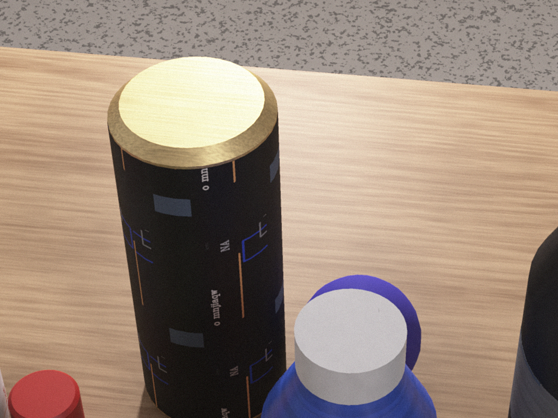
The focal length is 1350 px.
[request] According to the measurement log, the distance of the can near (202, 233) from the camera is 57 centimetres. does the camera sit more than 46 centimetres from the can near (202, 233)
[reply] yes
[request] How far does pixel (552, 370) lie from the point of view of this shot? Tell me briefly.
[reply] Depth: 46.5 centimetres.
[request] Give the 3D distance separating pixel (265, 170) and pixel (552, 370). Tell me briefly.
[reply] 16 centimetres
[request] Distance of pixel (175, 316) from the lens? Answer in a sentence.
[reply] That's 60.8 centimetres.
